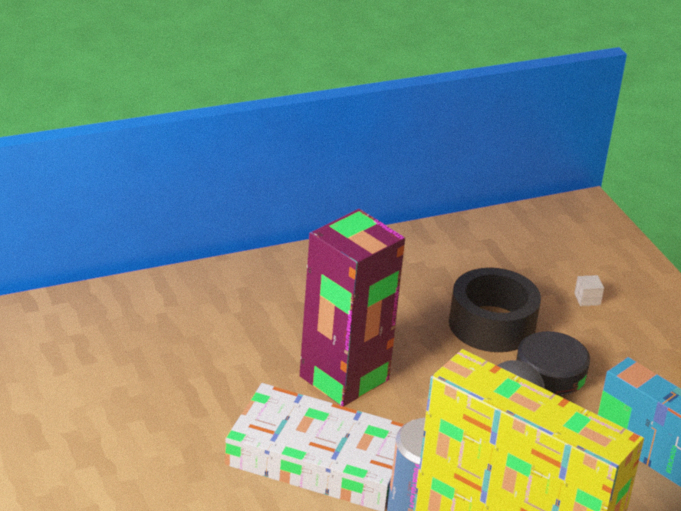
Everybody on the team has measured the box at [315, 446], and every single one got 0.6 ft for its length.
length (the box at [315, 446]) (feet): 0.6
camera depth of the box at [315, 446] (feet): 6.2
